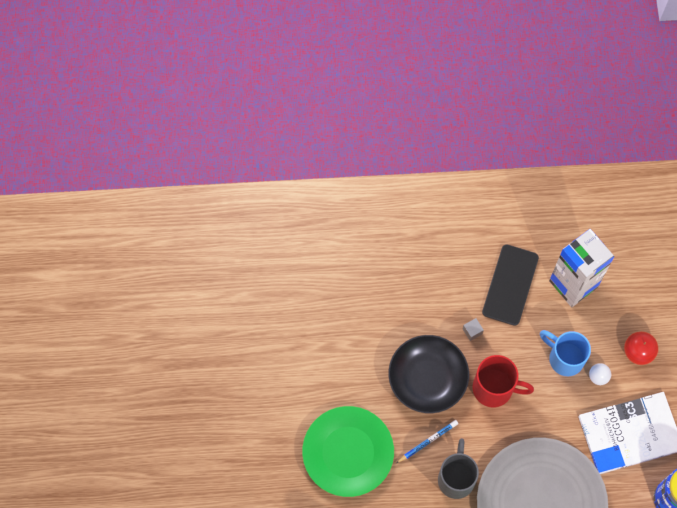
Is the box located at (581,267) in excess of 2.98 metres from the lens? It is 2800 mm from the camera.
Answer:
no
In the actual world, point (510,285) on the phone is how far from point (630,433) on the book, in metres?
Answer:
roughly 0.38 metres
